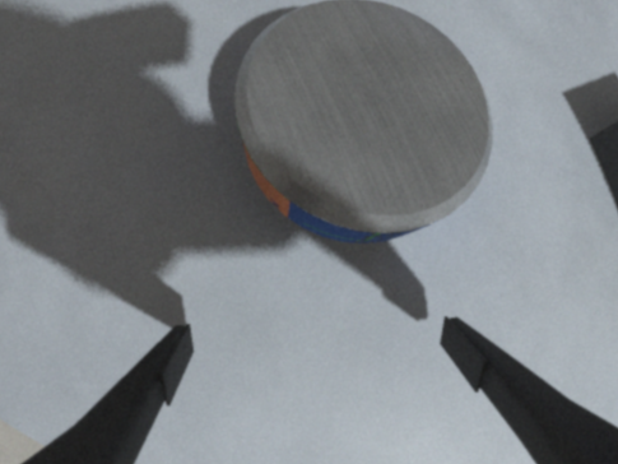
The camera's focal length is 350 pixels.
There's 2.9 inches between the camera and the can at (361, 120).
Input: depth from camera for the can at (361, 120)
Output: 2.9 inches
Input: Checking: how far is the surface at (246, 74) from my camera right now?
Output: About 2.9 inches
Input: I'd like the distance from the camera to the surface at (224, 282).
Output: About 3.6 inches
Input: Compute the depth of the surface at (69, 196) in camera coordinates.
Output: About 3.6 inches
